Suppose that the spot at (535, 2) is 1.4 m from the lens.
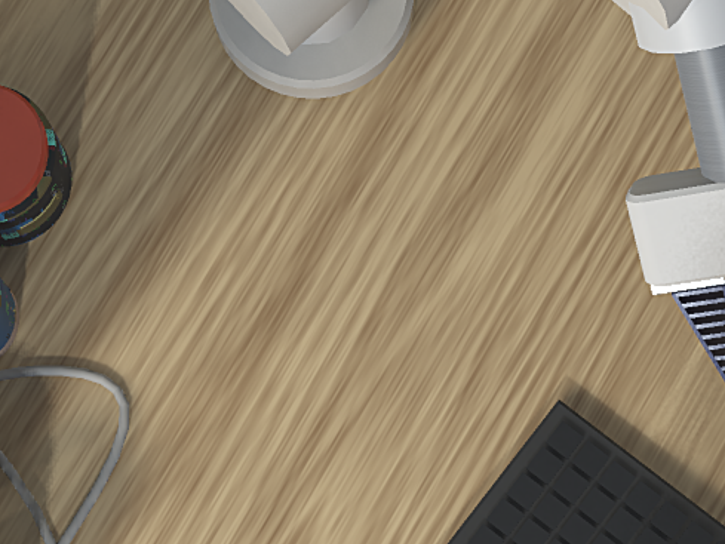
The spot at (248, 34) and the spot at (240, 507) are 0.2 m apart.
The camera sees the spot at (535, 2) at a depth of 1.4 m.
